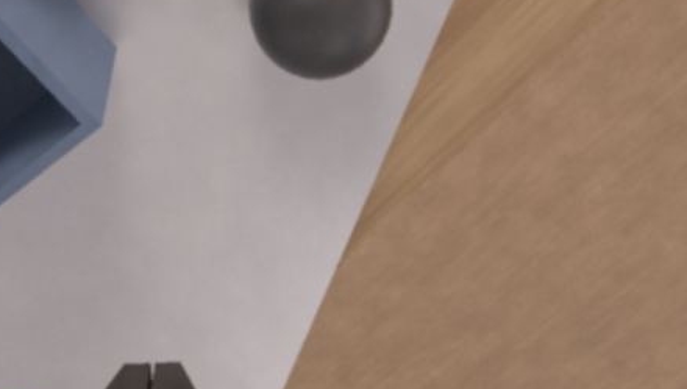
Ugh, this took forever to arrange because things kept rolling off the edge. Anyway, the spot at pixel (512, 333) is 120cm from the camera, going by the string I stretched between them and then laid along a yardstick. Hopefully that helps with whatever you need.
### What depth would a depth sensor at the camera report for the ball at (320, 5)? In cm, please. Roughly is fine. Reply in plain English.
It's 24cm away.

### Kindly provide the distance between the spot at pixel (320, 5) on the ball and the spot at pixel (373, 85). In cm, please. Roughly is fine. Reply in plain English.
7cm

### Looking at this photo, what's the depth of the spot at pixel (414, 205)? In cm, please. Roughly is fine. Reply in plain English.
It's 106cm away.

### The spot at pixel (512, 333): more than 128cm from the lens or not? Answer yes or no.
No.

